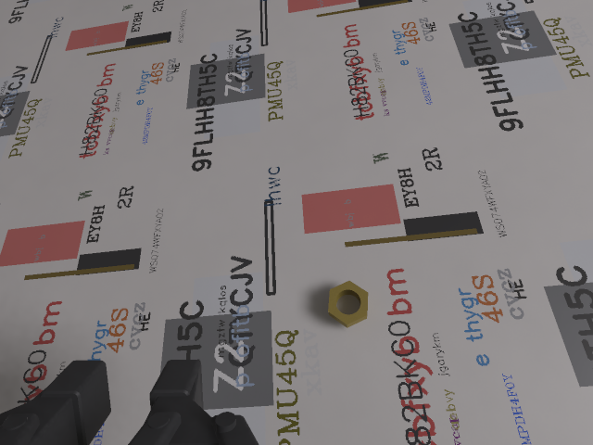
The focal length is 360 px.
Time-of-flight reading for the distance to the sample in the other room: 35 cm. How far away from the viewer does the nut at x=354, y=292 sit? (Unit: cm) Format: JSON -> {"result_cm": 18.3}
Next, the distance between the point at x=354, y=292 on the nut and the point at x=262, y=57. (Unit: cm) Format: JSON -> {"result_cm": 19.6}
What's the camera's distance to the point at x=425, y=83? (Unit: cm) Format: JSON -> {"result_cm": 24.4}
